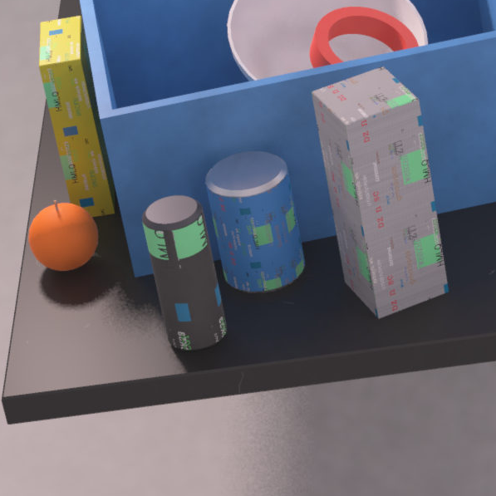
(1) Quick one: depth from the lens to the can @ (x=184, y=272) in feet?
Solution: 8.3
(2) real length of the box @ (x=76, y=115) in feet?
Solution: 0.6
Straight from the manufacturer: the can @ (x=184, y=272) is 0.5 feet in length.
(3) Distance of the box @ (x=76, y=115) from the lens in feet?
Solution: 9.7
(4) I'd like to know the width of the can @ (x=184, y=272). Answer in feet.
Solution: 0.2
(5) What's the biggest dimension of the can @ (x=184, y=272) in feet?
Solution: 0.5
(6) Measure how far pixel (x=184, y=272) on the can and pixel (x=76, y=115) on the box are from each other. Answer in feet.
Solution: 1
